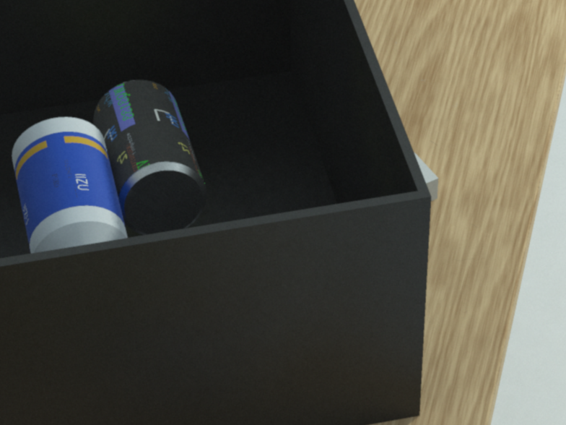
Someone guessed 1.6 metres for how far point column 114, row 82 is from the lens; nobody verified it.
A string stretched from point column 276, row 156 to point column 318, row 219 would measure 0.36 metres.
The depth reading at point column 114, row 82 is 1.82 metres.
